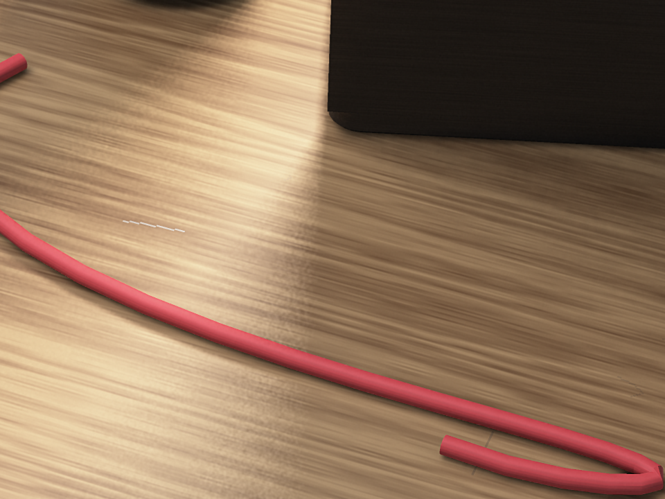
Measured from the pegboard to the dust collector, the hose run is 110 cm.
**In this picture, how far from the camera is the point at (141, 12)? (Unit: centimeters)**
about 77.6 cm

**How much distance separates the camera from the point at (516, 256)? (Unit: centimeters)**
about 70.4 cm

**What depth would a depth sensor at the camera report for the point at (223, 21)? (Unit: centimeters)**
about 77.4 cm

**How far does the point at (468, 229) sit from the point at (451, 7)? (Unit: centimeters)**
about 5.6 cm

